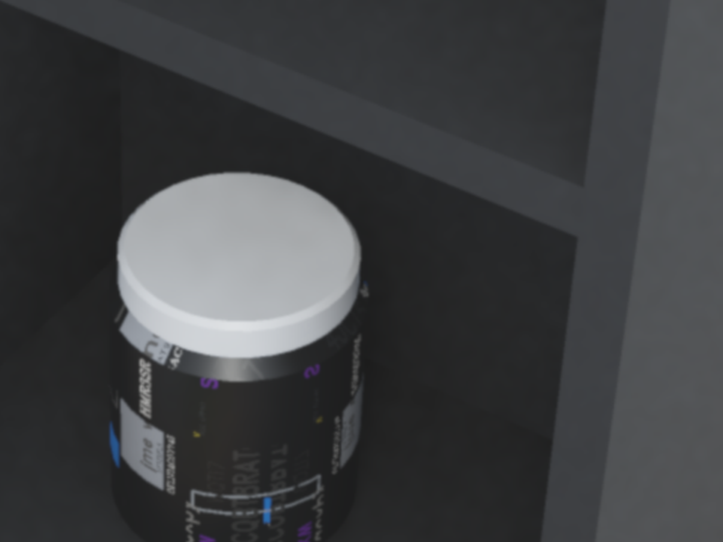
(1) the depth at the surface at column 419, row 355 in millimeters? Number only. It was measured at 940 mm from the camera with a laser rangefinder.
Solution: 940
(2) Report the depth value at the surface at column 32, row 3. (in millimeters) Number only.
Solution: 732
